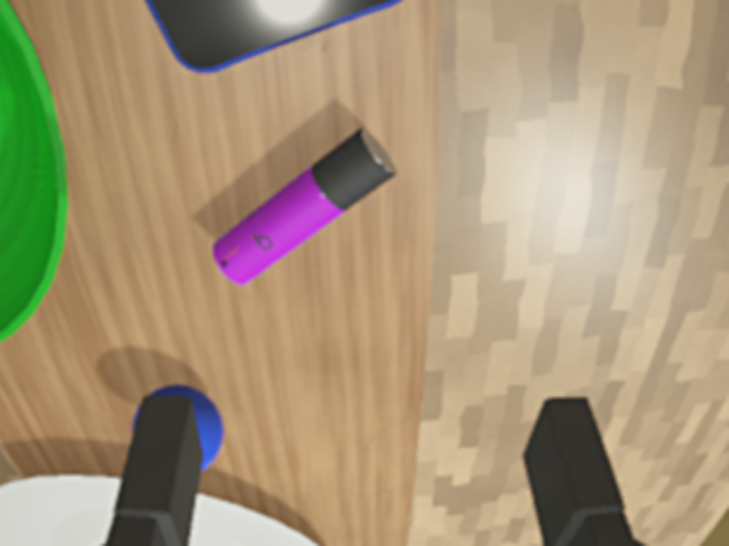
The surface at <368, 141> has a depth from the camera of 7.3 in.
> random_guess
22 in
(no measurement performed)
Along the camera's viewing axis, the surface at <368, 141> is 7.3 in out.
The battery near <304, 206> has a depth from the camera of 7.5 in.
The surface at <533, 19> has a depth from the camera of 6.9 in.
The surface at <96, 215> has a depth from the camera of 8.2 in.
